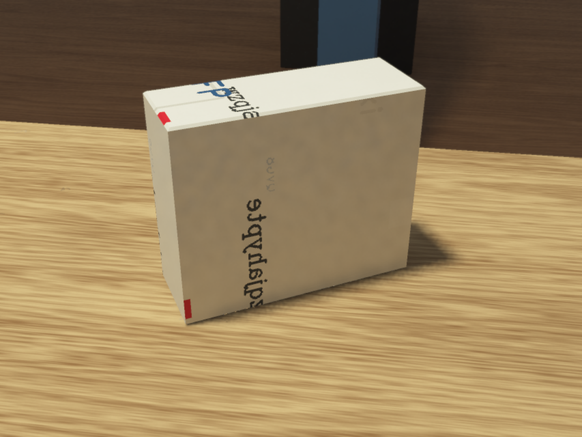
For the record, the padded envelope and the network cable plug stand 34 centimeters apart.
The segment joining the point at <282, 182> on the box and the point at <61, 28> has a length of 252.7 centimeters.
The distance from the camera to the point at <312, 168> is 22.5 centimeters.
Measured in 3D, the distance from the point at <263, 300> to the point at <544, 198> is 13.9 centimeters.
